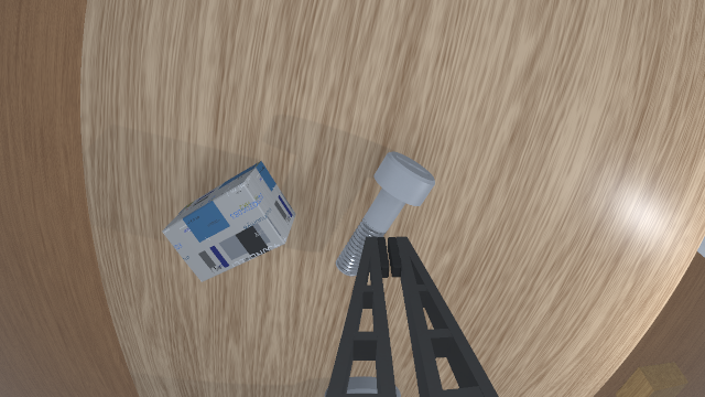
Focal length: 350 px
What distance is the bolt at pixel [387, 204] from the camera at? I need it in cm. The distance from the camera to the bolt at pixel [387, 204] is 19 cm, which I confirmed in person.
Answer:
19 cm, as you mentioned.
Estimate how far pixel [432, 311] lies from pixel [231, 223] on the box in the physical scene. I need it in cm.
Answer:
It comes to 14.2 cm.
